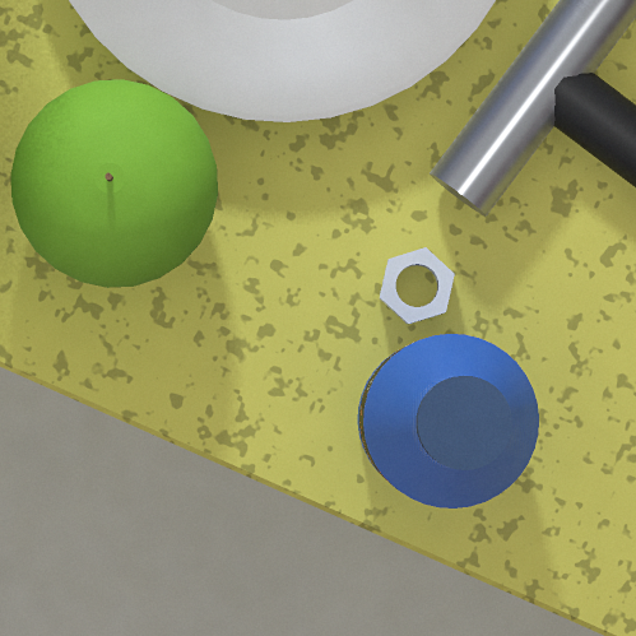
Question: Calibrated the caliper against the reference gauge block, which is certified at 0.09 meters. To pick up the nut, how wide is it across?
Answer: 0.03 meters.

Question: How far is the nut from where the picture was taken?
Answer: 1.34 meters.

